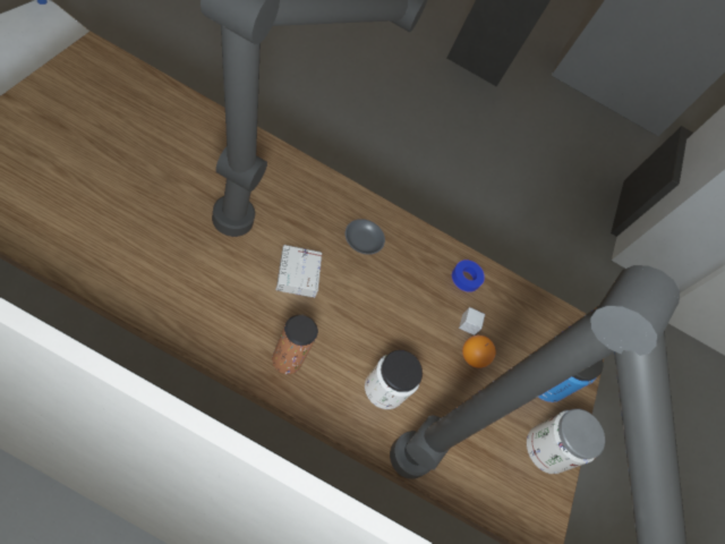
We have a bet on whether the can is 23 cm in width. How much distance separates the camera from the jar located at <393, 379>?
It's roughly 94.3 cm from the lens.
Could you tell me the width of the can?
About 4.7 cm across.
